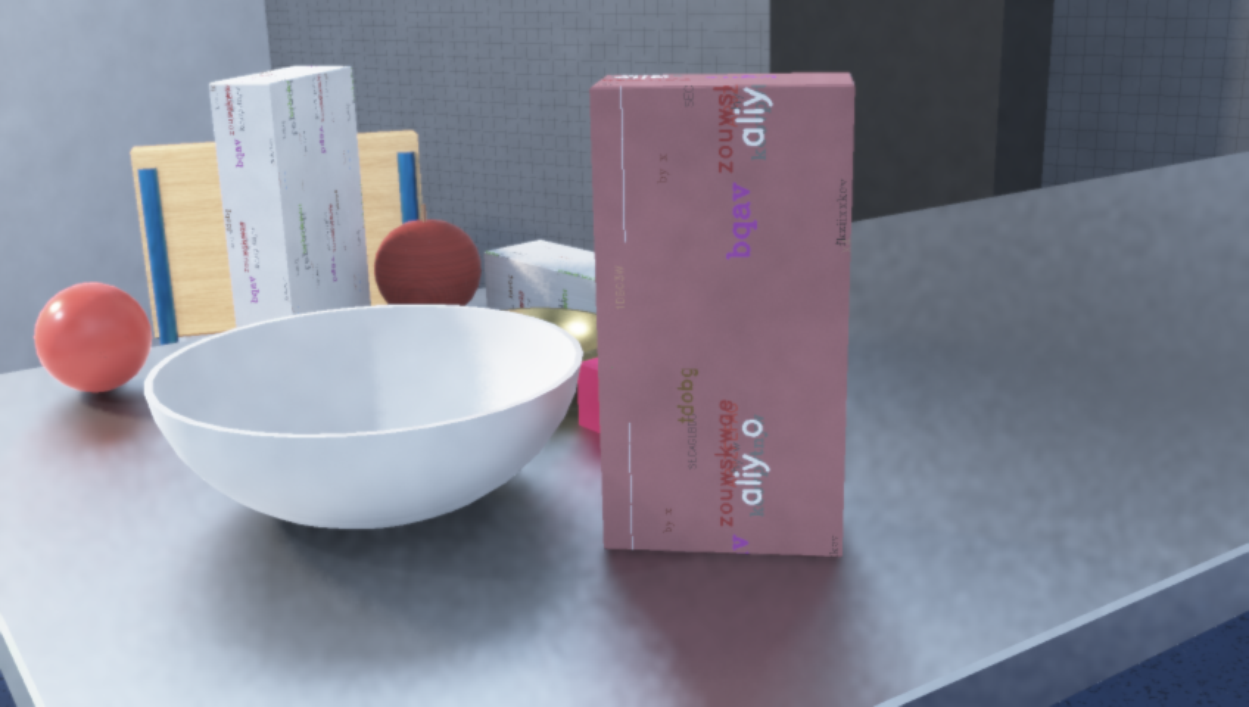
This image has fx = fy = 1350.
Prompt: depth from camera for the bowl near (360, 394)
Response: Approximately 627 mm.

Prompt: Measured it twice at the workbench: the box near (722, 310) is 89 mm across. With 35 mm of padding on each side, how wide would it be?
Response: That would be 159 mm.

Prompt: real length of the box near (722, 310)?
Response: 176 mm end to end.

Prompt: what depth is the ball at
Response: The camera is 679 mm from the ball.

